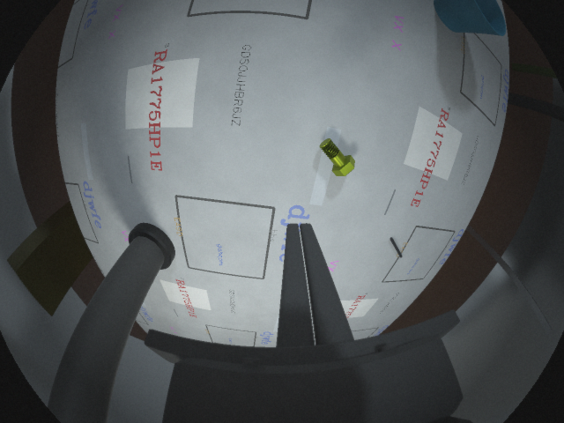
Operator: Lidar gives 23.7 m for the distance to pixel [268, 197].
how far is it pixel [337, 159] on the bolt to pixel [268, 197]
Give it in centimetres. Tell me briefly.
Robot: The distance is about 9.7 centimeters.
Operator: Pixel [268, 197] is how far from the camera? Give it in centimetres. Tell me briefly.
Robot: 23.7 m can't be right. It looks like about 23.7 centimeters.
